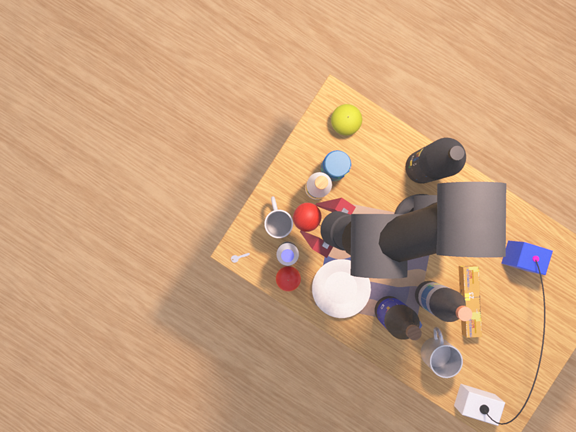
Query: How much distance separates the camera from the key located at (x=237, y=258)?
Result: Around 4.9 feet.
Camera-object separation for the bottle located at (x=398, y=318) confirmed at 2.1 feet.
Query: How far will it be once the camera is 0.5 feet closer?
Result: 1.6 feet.
